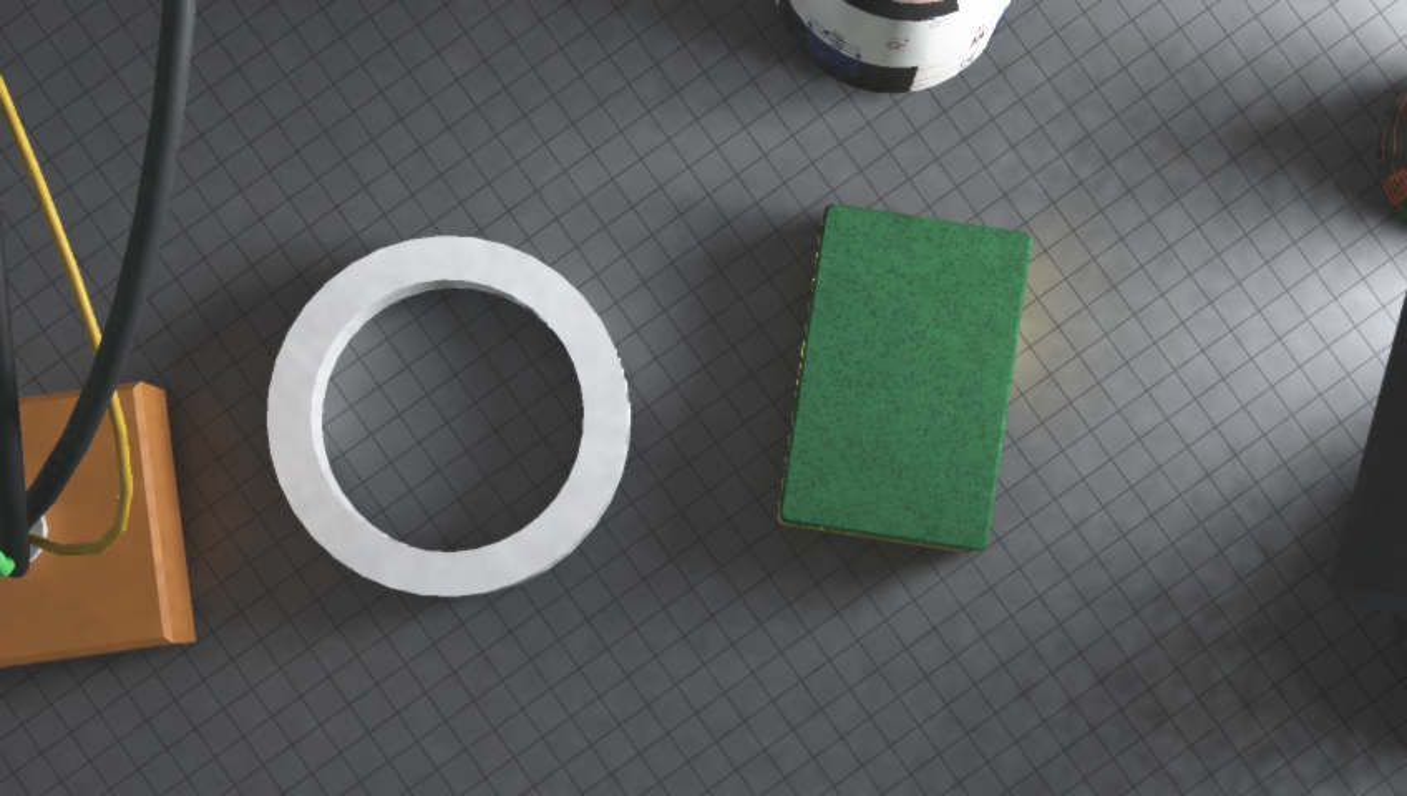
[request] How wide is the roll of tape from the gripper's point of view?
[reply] Around 10.1 cm.
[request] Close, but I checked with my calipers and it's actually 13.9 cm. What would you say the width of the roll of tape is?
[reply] 13.9 cm.
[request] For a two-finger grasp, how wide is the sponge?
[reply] Around 8.1 cm.
